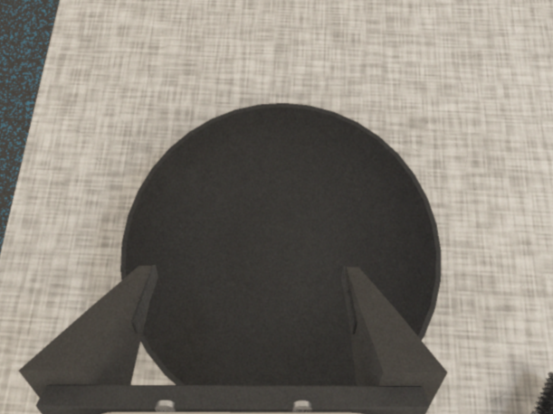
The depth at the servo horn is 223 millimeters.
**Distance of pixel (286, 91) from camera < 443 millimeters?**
Yep

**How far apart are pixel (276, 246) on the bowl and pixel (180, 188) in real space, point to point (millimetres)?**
78

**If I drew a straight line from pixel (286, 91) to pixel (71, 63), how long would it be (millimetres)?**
181

